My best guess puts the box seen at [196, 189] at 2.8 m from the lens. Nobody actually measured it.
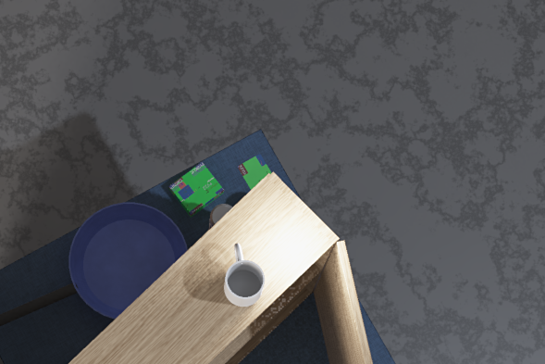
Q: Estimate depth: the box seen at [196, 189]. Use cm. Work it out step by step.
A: Physical size ≈ 8.4 cm
Edge pixels: (179, 201), (213, 176)
Size in pixels = √((213 − 179)² + (201 − 176)²) = 42 px
Focal length ≈ 1930 px
Depth = focal length × physical size ÷ size in pixels = 1930 × 8.4 ÷ 42 = 386.0 cm
